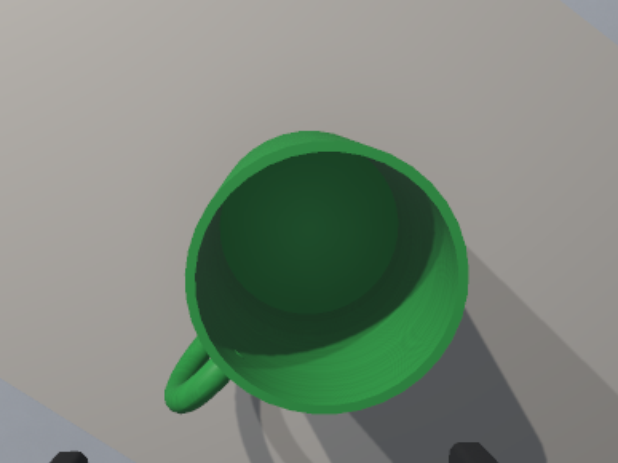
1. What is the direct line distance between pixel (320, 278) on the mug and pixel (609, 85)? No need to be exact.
approximately 14cm
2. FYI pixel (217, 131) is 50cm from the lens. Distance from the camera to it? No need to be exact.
50cm
